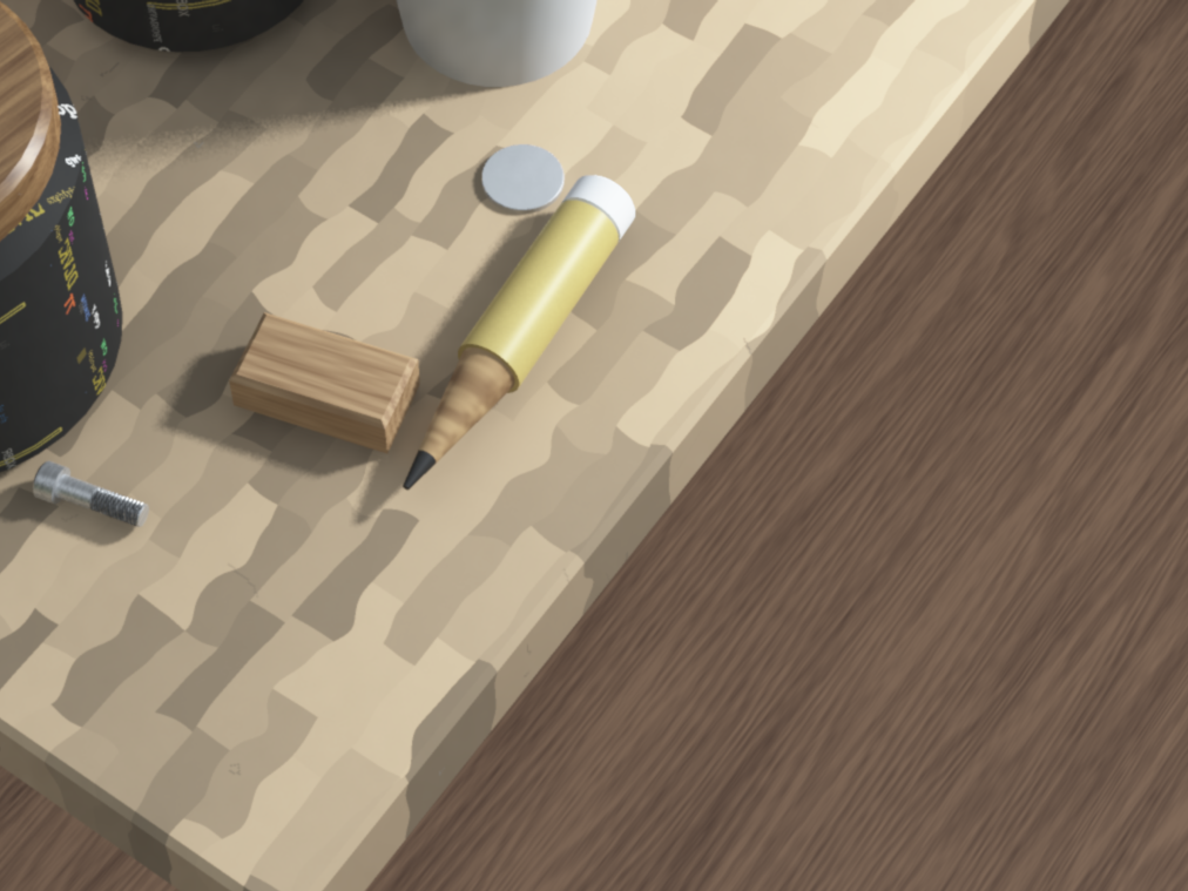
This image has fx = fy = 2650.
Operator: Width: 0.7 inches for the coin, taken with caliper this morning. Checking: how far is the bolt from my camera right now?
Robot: 21.2 inches
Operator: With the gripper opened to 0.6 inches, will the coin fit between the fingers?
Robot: No
